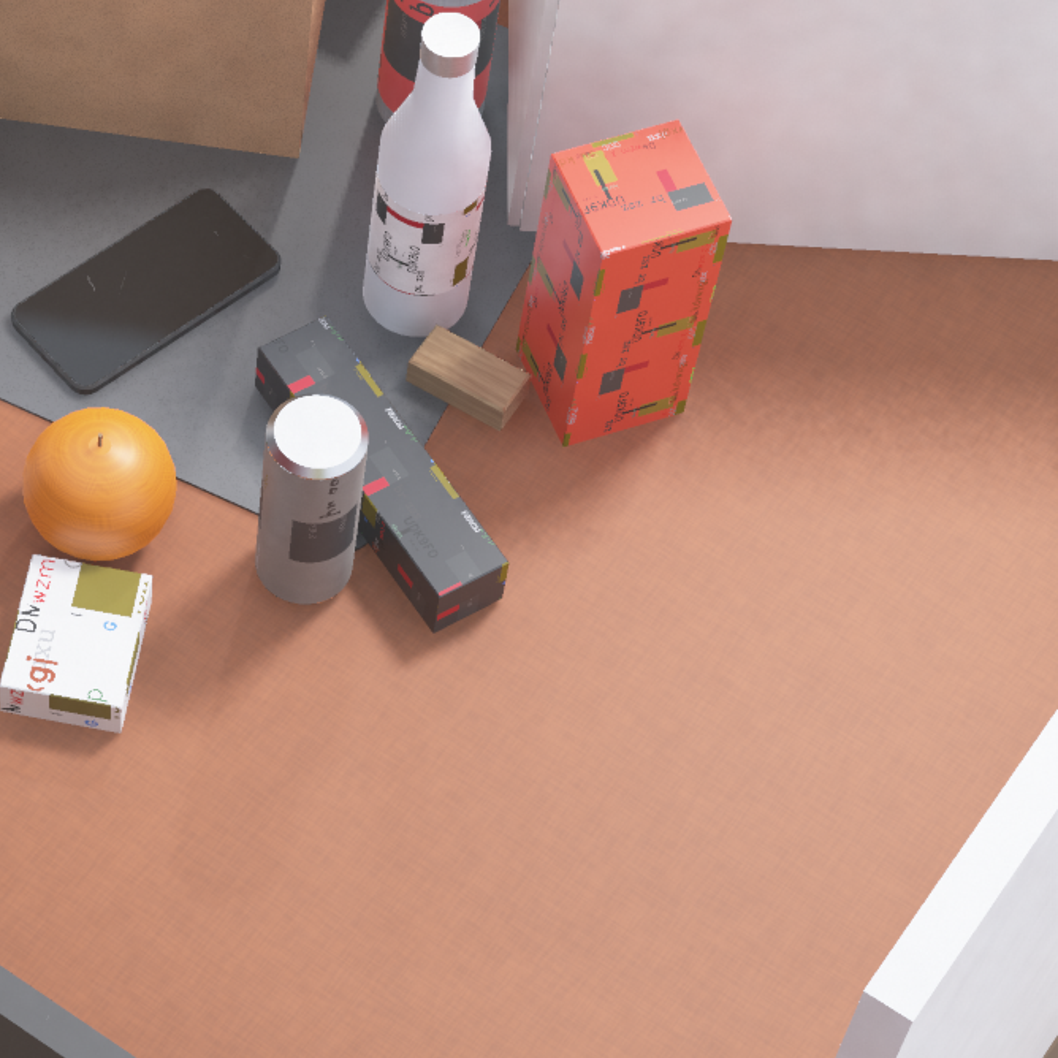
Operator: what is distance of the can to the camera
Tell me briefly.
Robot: 1.95 m or so.
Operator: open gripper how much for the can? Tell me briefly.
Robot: Something like 0.05 m.
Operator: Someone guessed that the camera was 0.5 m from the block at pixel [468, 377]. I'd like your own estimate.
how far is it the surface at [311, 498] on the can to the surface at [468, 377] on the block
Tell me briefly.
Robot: 0.19 m or so.
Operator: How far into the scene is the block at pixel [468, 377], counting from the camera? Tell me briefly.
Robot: Approximately 2.1 m.
